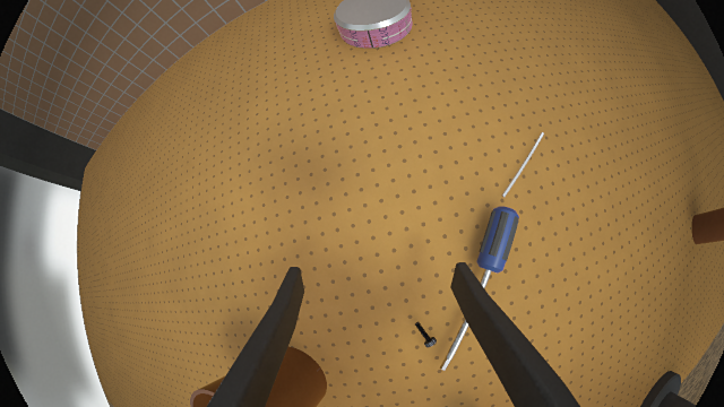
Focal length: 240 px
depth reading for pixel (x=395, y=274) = 0.179 m
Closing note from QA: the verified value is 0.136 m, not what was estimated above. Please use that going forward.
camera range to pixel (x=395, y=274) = 0.136 m
